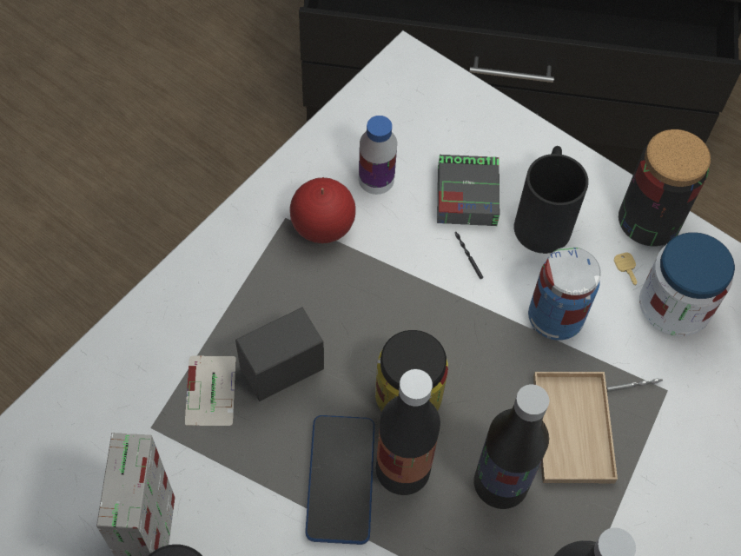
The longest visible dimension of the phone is 14 cm.
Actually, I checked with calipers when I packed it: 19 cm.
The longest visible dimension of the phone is 19 cm.
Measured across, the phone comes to 9 cm.
